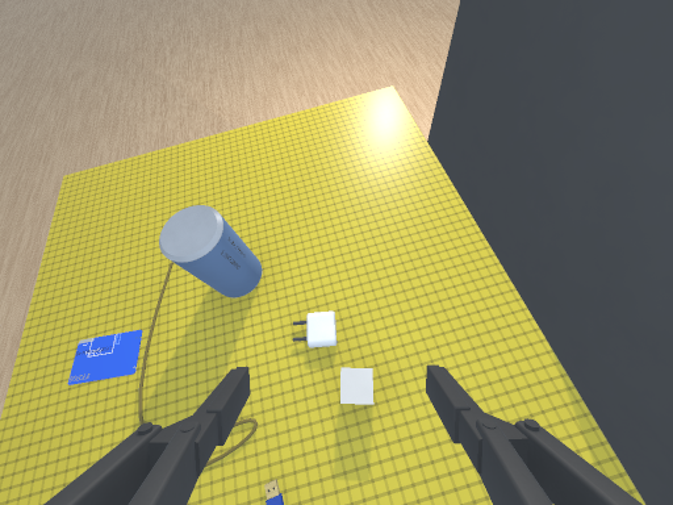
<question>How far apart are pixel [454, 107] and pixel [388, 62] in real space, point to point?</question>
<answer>approx. 1538 mm</answer>
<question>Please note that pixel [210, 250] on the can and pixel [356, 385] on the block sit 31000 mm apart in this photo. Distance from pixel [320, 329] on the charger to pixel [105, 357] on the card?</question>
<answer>approx. 278 mm</answer>
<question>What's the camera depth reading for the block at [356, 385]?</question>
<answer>approx. 279 mm</answer>
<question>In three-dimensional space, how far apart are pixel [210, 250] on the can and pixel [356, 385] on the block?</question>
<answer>31000 mm can't be right. It looks like about 196 mm.</answer>
